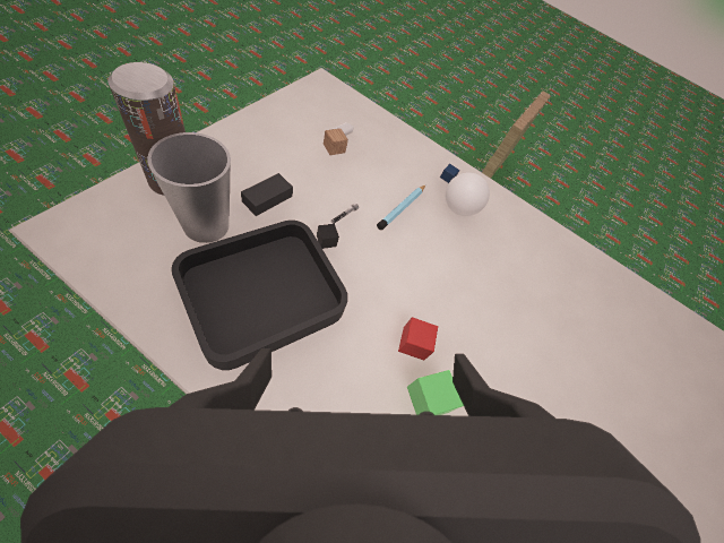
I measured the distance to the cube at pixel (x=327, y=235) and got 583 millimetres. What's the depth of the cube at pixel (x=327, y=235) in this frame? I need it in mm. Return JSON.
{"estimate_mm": 583}
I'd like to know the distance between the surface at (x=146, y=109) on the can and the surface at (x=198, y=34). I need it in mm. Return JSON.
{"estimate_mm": 3269}
